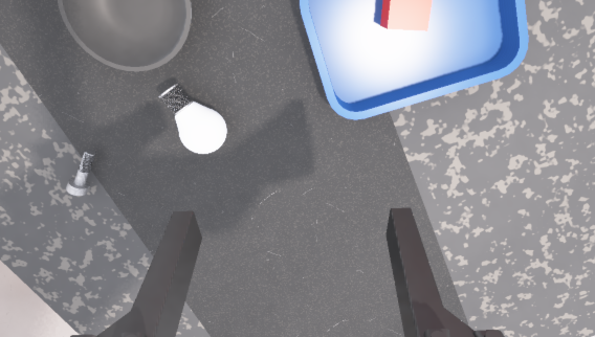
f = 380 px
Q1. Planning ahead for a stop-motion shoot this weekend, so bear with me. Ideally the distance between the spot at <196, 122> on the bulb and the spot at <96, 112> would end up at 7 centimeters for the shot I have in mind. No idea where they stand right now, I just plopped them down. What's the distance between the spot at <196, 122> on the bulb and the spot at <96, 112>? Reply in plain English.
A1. 9 centimeters or so.

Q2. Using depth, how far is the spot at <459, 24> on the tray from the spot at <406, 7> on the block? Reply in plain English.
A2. I'd say 5.2 centimeters.

